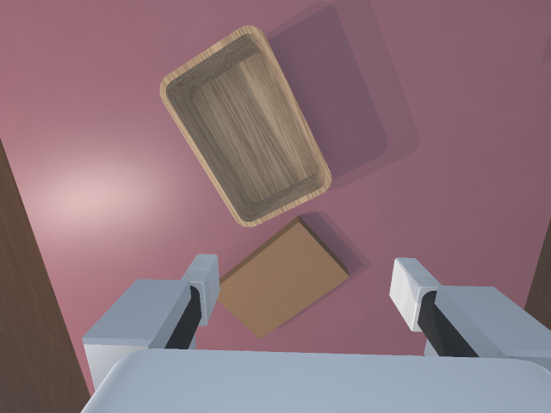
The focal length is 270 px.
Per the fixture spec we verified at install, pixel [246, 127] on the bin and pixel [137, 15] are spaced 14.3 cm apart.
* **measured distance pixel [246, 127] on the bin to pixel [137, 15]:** 14.3 cm.
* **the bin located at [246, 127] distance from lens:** 27.8 cm.
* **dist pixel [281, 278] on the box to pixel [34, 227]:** 30.8 cm.
